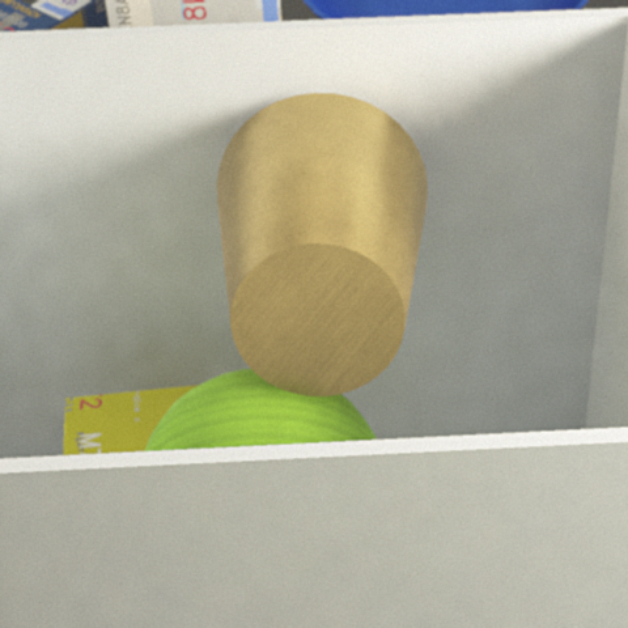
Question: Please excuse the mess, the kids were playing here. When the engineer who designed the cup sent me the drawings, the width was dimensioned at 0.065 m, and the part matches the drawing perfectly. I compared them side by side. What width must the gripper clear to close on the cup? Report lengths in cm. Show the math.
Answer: Actual size ≈ 6.5 cm (as stated)
So the width is 6.5 cm.
